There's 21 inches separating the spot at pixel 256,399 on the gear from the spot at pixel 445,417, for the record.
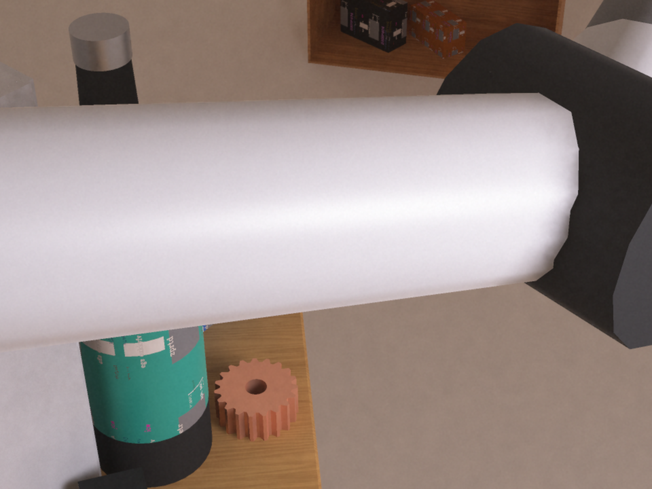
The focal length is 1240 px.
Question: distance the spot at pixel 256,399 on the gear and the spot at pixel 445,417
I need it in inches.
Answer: 21 inches

